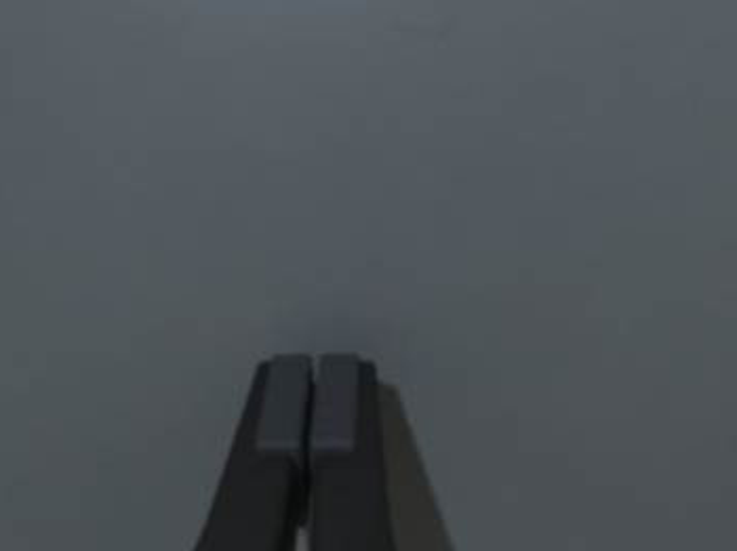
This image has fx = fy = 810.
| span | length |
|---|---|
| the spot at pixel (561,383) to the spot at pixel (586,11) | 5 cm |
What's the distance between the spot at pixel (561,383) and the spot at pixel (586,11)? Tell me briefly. No need to estimate: it's 5 cm.
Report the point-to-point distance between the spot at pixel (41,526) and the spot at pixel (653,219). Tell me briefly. Straight line: 10 cm.
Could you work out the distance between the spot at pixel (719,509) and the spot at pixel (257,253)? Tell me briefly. Straight line: 7 cm.
